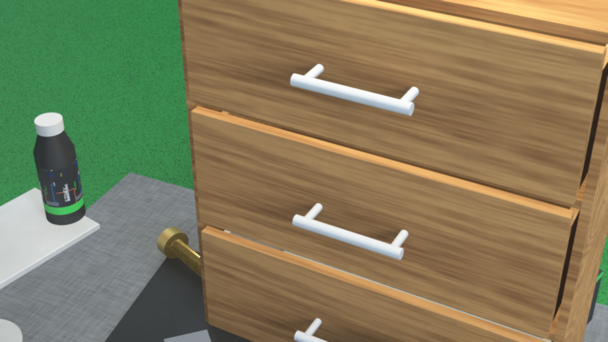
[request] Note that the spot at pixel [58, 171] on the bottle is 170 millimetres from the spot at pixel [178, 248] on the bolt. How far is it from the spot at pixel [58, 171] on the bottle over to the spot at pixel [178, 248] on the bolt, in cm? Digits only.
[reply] 17
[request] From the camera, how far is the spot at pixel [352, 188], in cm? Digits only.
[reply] 66
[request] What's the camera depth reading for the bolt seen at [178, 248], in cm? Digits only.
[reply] 90.1
